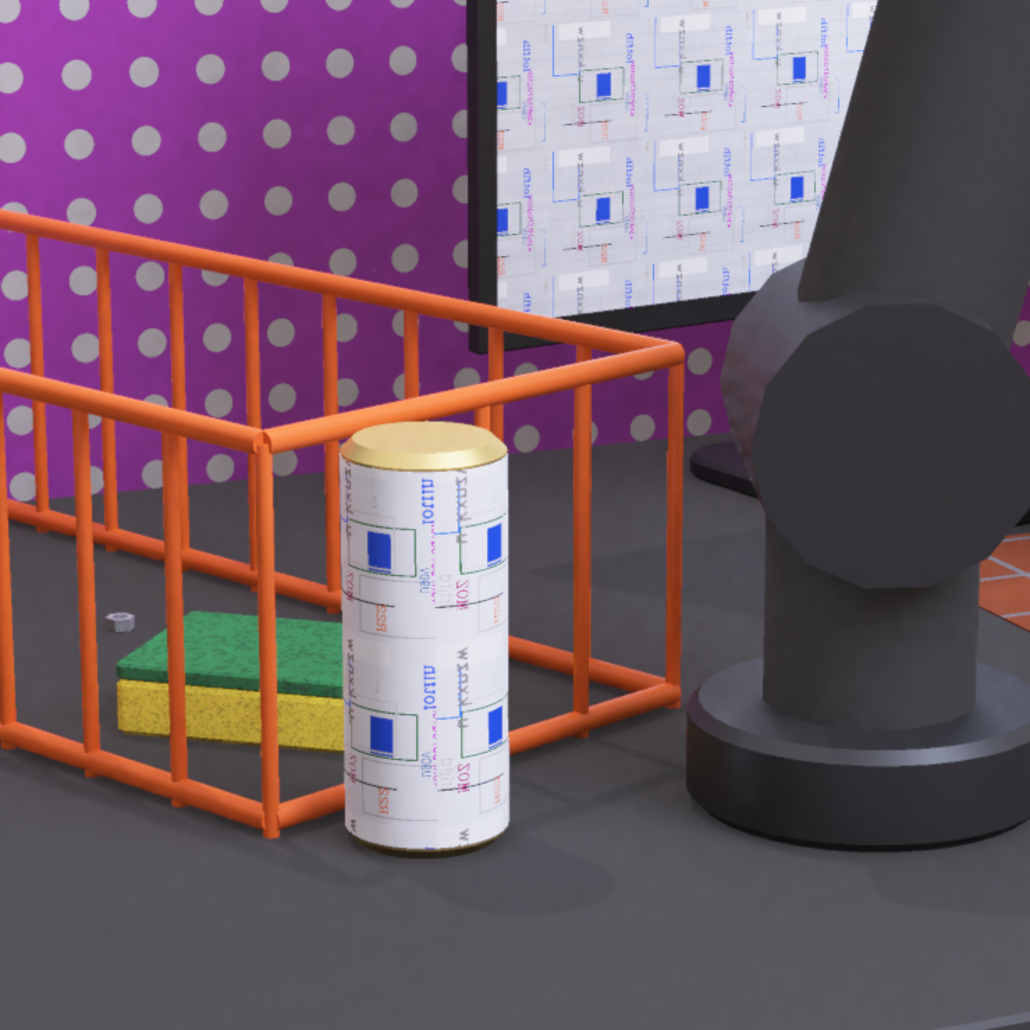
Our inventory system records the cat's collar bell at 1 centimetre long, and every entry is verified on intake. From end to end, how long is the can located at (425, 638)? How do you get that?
Depth: about 117.7 cm
Edge pixels: (423, 422), (423, 858)
Size in the image = 858 - 422 = 436 px
Focal length: about 3680 px
Physical size = depth * size in the image / focal length = 117.7 * 436 / 3680 = 13.9 cm
